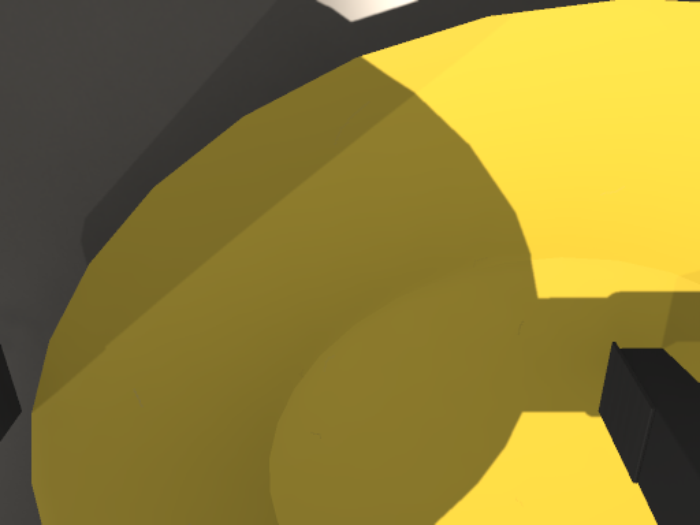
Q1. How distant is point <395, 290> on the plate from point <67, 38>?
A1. The vector from point <395, 290> on the plate to point <67, 38> has a length of 58 mm.

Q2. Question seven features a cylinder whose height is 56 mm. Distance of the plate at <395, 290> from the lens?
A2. The range from the camera to the plate at <395, 290> is 99 mm.

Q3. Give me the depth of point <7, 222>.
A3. In camera coordinates, point <7, 222> has a depth of 101 mm.

